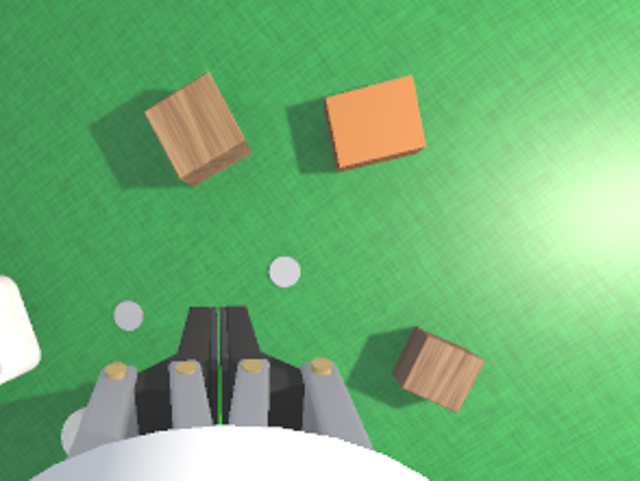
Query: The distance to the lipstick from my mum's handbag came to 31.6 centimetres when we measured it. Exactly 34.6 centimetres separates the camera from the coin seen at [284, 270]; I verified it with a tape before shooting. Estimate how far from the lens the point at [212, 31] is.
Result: 34.7 centimetres
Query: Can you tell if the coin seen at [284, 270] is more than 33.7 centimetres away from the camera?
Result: yes
